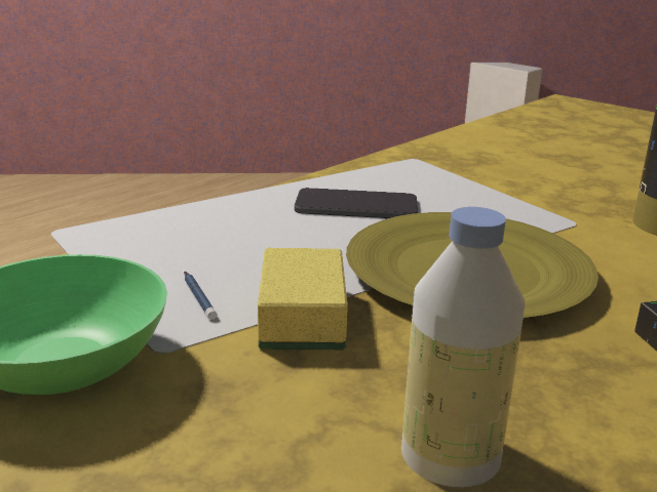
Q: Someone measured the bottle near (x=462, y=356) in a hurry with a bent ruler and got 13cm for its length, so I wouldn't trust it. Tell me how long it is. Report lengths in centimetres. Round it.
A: Roughly 17cm at its longest.
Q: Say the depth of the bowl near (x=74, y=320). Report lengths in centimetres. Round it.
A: Its depth is about 61cm.
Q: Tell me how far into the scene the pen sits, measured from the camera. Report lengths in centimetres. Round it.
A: Roughly 65cm.
